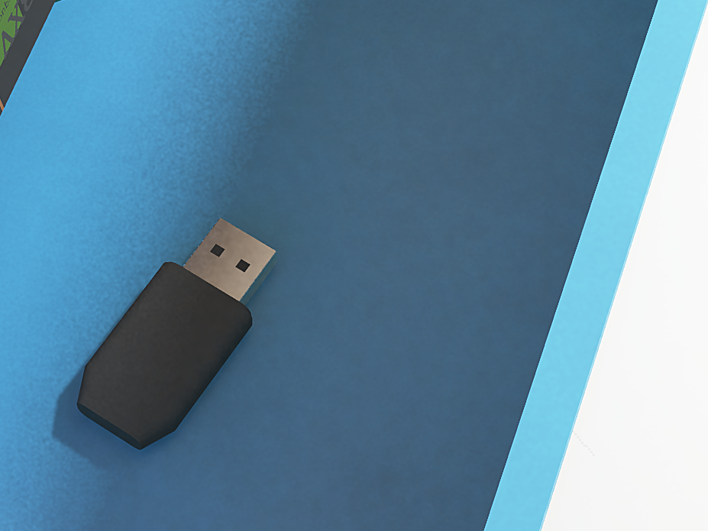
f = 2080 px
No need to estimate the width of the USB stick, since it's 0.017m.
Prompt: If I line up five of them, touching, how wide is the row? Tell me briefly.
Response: It works out to 0.085m.

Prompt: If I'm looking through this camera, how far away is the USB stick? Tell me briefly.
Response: It's 0.321m away.

